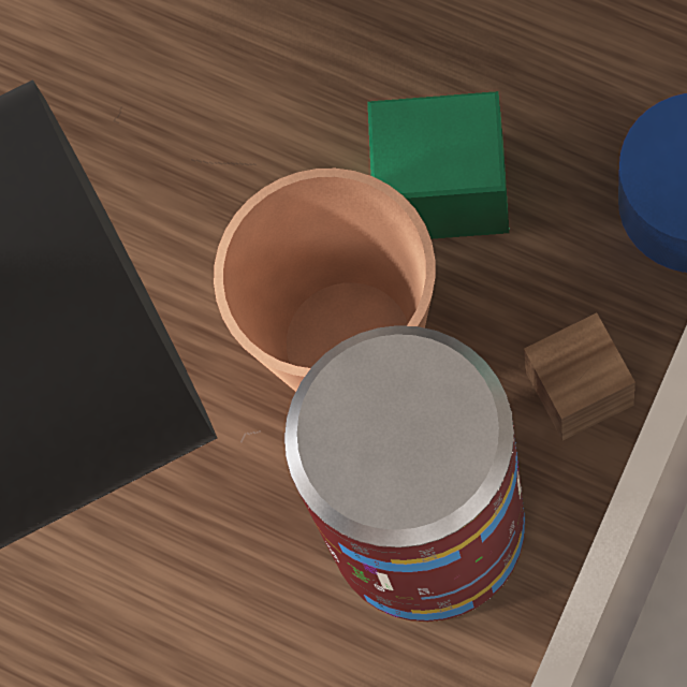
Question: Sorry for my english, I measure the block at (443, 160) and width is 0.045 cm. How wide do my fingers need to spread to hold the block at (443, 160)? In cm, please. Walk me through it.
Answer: 0.045 cm can't be right, so I'll go by the picture.
Depth ≈ 73.1 cm
Opposite edges: (370, 172), (503, 162)
Size in pixels = √((503 − 370)² + (172 − 162)²) = 133 px
Focal length ≈ 2170 px
Actual size = depth × size in pixels ÷ focal length = 73.1 × 133 ÷ 2170 = 4.5 cm
